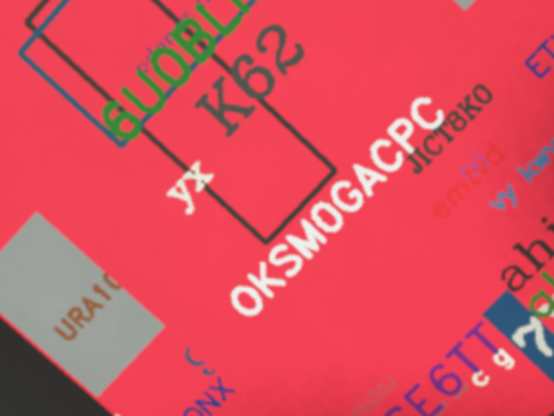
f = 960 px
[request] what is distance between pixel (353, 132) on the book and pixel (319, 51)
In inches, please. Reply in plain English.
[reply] 0.6 inches or so.
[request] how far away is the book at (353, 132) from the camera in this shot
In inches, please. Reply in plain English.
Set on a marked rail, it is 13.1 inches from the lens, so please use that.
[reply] The answer is 13.1 inches.
